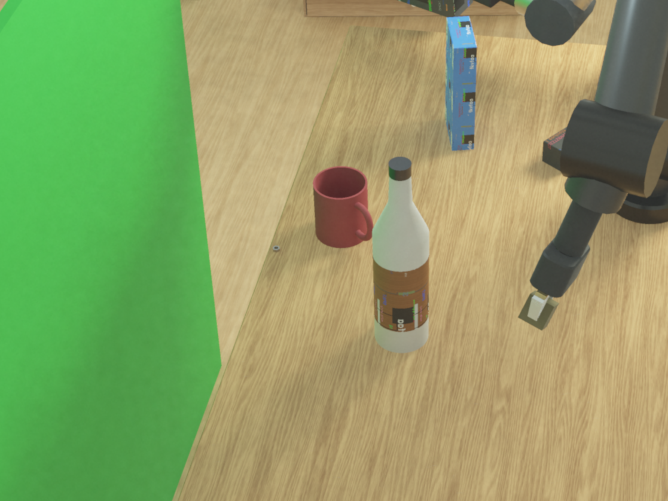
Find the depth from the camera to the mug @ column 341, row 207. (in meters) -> 2.28 metres.
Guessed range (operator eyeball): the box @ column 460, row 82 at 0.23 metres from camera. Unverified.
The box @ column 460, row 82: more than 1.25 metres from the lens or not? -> Yes.
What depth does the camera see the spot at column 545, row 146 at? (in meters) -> 2.45 metres.
